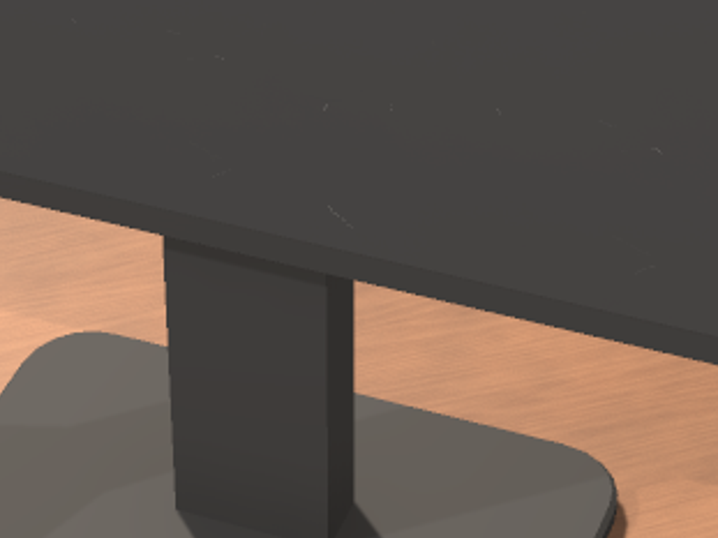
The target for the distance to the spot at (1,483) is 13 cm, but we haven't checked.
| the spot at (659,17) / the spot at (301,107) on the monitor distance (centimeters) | 11.9 |
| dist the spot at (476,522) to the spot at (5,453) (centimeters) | 16.5 |
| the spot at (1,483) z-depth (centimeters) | 105.9 |
